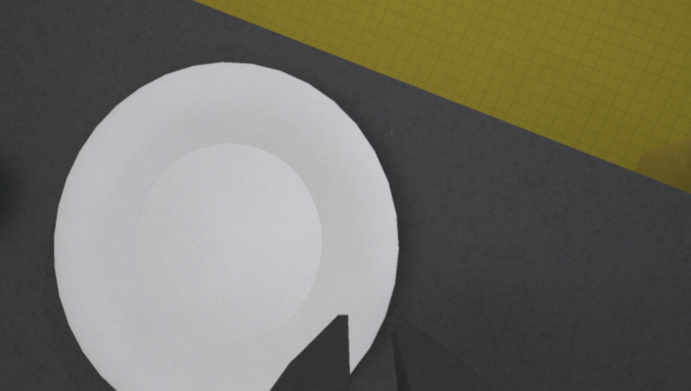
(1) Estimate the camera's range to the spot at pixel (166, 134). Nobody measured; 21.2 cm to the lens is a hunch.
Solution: 27 cm
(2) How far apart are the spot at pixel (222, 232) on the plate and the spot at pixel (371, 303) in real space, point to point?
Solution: 9.4 cm
